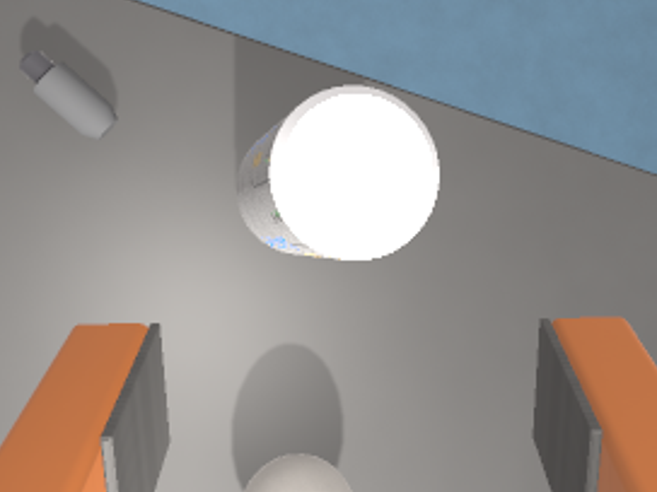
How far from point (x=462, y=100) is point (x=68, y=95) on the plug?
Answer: Approximately 36.9 inches
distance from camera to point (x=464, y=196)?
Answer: Approximately 17.3 inches
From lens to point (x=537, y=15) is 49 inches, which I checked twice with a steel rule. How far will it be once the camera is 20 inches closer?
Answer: 29 inches
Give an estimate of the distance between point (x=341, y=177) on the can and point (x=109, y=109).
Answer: Approximately 5.5 inches
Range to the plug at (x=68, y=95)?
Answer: Approximately 14.5 inches
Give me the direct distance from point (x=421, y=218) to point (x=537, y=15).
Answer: Approximately 41.4 inches
